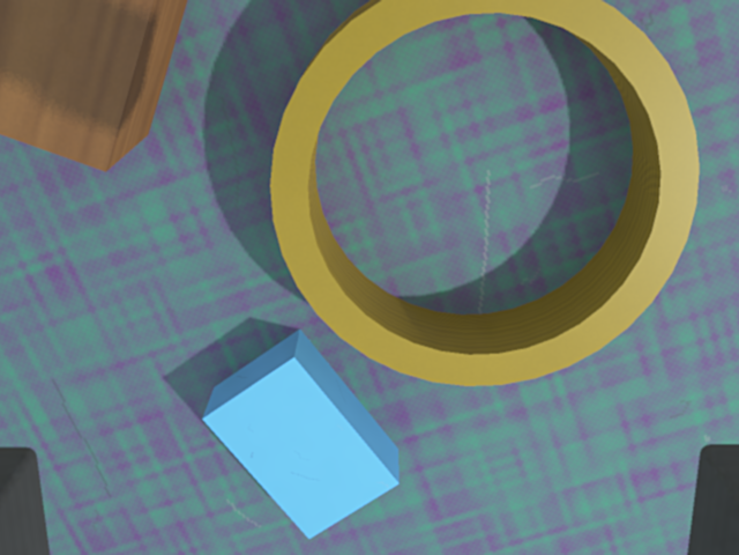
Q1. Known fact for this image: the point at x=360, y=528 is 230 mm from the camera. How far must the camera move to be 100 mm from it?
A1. 130 mm

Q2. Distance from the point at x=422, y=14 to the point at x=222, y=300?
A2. 80 mm

